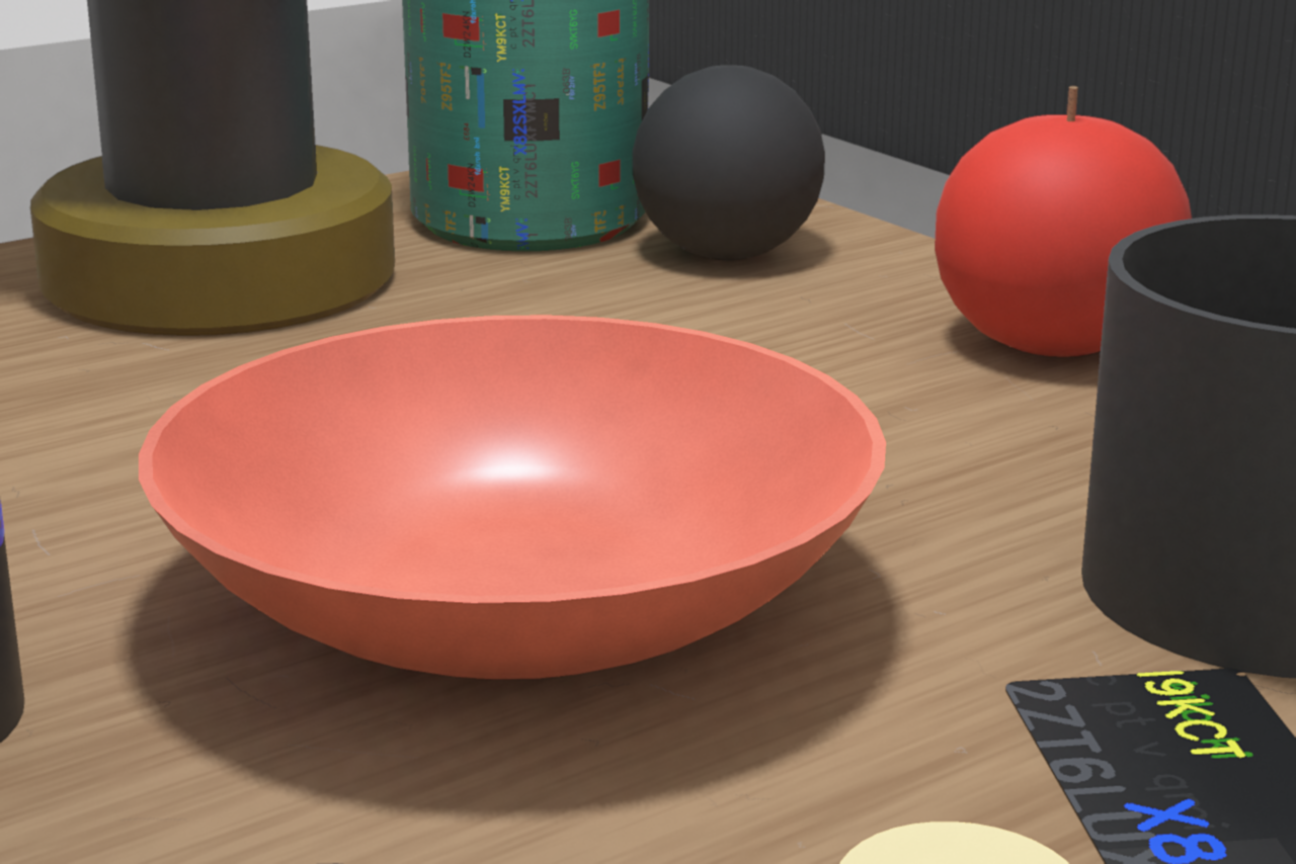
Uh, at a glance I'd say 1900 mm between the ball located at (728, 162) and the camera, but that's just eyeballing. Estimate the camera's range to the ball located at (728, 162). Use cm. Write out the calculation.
Real span ≈ 6.5 cm
Endpoints: (632, 162), (824, 162)
Apparent span = 824 − 632 = 192 px
Focal length ≈ 2140 px
Distance = focal length × real span / apparent span = 2140 × 6.5 / 192 = 72.4 cm
